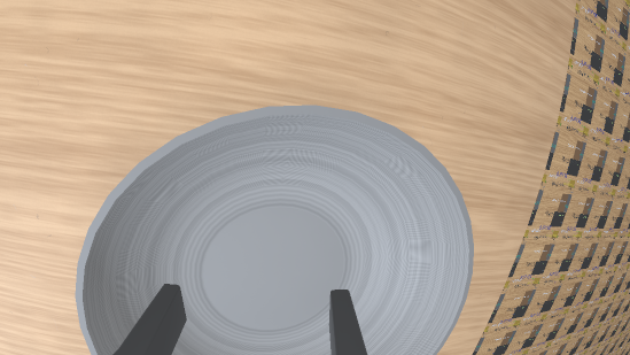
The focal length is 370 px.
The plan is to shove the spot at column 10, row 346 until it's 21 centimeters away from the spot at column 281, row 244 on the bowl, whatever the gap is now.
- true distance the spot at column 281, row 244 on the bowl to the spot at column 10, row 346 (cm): 19
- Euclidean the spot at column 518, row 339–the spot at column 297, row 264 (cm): 170
